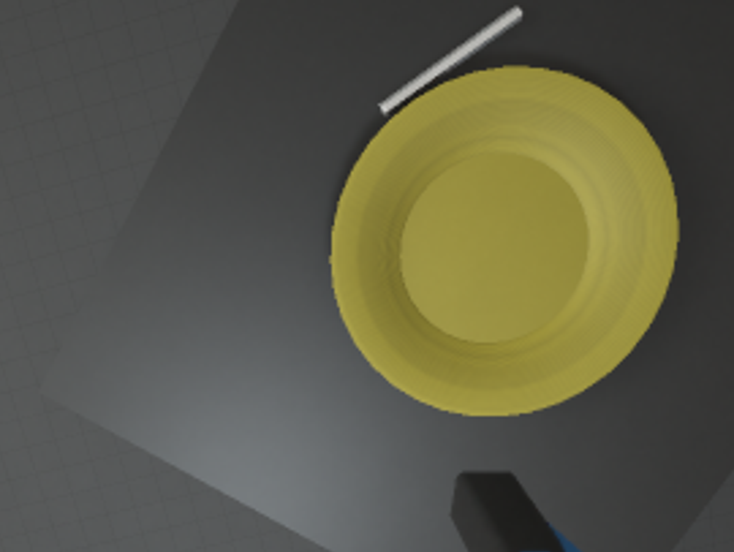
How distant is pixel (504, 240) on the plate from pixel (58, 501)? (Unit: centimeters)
25.8 centimeters
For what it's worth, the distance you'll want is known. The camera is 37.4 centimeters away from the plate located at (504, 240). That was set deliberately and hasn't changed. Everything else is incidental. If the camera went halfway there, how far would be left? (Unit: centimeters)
18.7 centimeters
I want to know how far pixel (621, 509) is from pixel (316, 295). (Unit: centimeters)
19.3 centimeters
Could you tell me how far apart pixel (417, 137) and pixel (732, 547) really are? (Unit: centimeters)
26.8 centimeters
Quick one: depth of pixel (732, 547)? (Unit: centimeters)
40.5 centimeters
